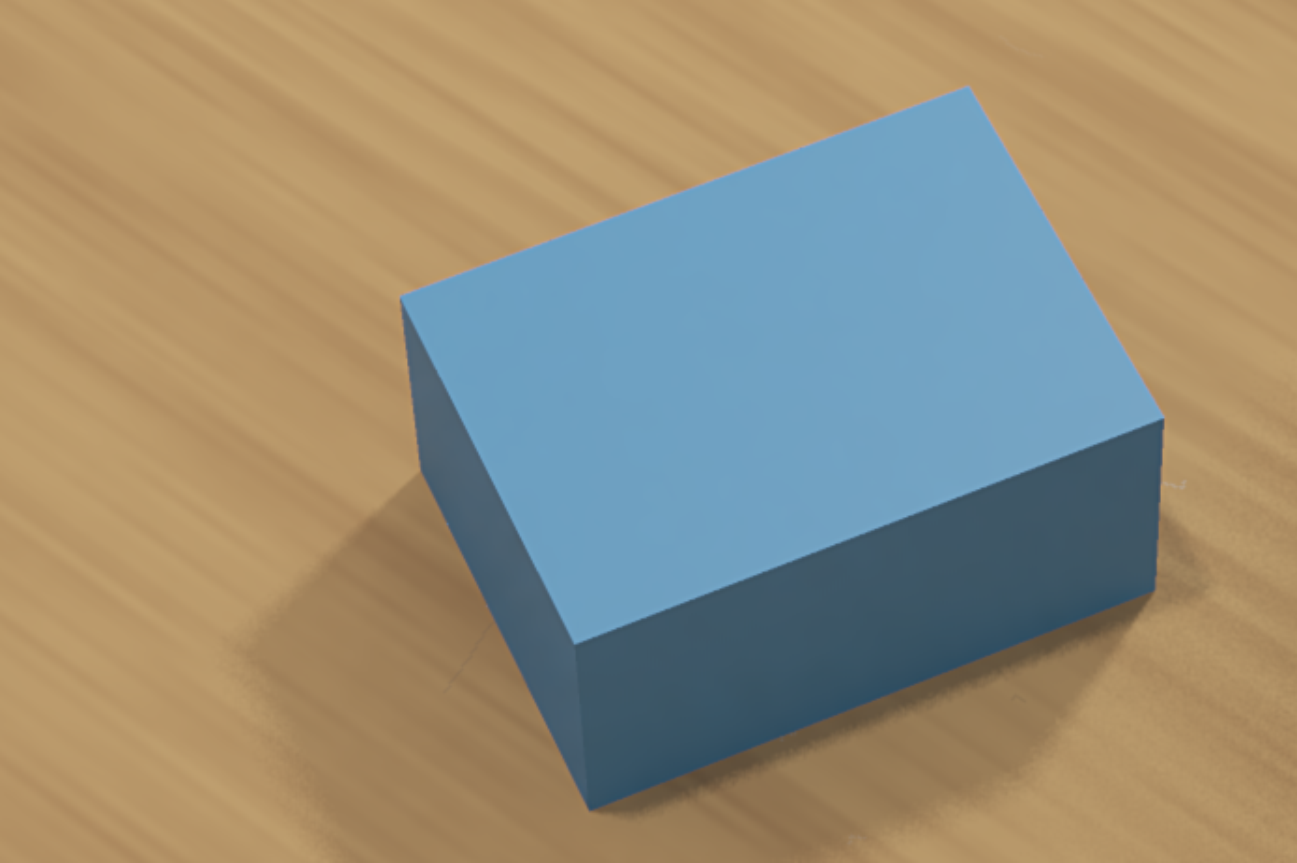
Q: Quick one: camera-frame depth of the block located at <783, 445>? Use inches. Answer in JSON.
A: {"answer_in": 27}
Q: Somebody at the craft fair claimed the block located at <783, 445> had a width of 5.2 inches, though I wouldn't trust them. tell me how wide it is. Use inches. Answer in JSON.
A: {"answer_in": 3.1}
